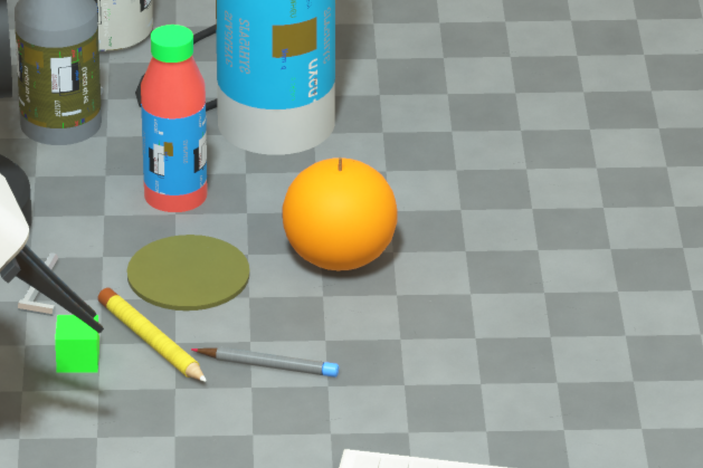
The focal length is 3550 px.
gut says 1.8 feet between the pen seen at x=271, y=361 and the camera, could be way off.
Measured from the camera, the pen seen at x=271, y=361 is 7.9 feet away.
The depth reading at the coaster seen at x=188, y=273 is 8.2 feet.
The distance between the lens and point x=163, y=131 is 8.3 feet.
